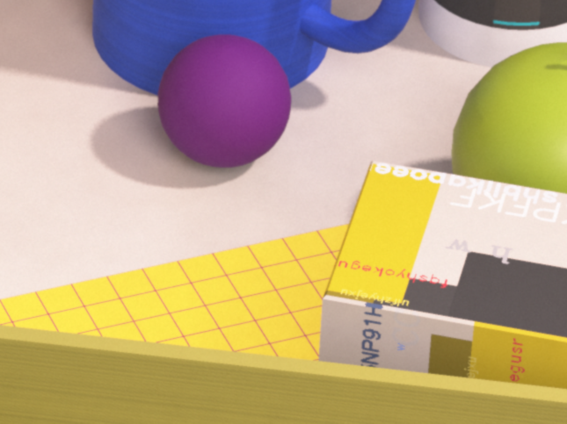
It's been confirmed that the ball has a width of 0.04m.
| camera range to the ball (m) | 1.38 |
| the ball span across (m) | 0.04 |
